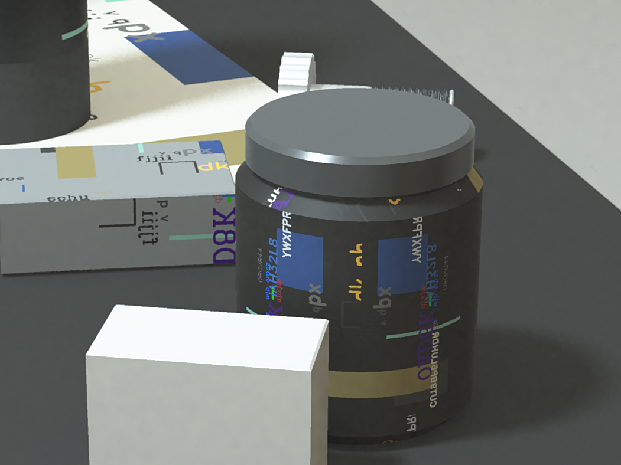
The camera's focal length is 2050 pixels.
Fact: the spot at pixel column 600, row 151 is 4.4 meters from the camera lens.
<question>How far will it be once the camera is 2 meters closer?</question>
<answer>2.4 meters.</answer>
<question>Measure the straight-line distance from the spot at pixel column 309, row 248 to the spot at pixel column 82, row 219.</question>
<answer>0.225 meters.</answer>
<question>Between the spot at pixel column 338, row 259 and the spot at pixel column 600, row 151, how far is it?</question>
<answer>3.639 meters.</answer>
